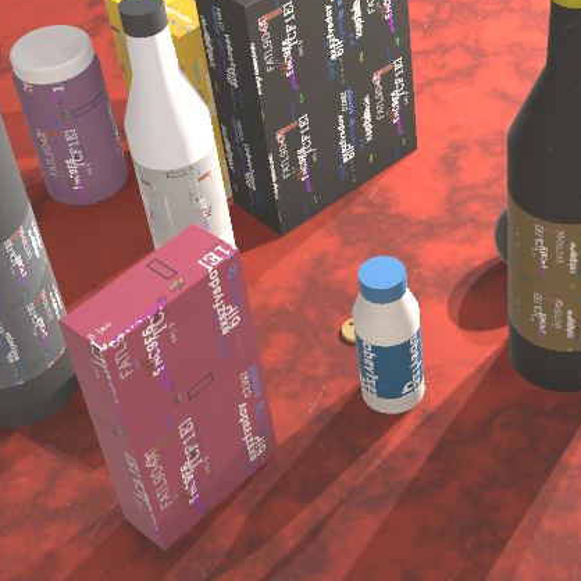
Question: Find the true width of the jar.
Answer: about 0.066 m

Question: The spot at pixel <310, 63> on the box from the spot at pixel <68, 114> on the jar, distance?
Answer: about 0.197 m

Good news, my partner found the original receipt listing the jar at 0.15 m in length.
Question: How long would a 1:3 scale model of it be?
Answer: 0.05 m

